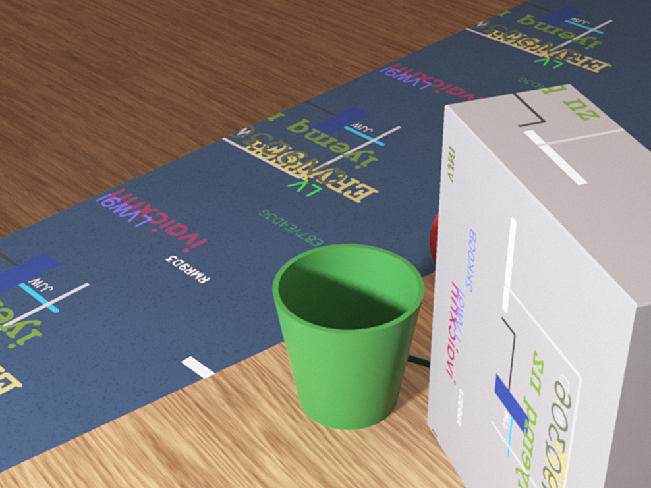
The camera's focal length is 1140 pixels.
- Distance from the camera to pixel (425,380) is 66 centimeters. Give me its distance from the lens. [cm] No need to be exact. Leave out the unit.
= 66
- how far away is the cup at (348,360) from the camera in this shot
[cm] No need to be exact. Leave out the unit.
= 59
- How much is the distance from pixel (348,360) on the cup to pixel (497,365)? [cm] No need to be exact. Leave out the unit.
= 10
